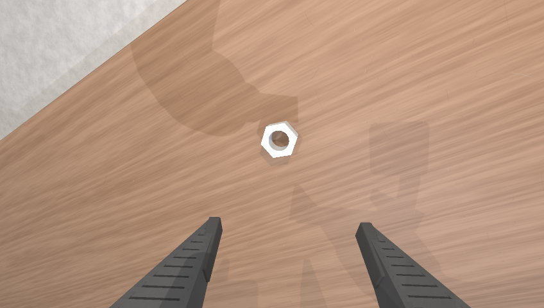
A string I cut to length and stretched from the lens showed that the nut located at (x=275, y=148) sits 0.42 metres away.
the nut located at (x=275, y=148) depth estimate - 0.42 metres
